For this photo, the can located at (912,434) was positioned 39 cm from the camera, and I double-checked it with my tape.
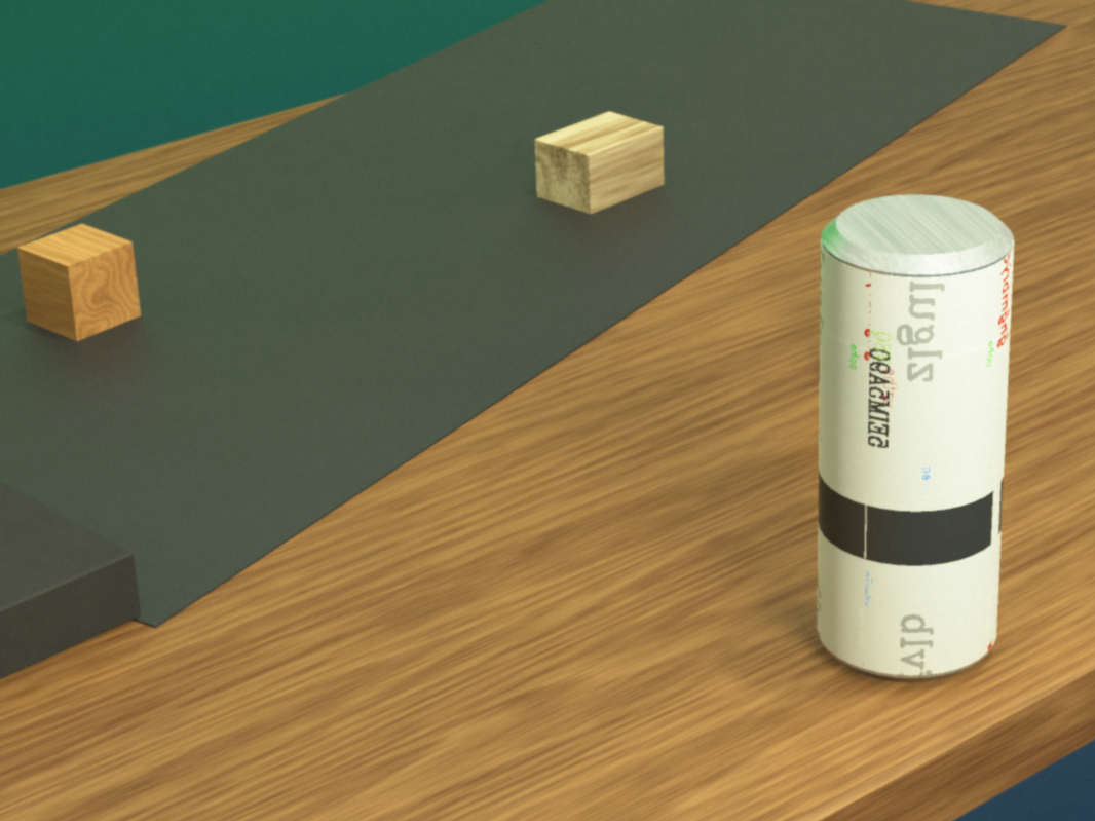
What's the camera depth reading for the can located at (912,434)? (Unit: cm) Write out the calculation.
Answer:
Depth ≈ 39.0 cm (as stated)
No estimate is needed, so the answer is 39.0 cm.
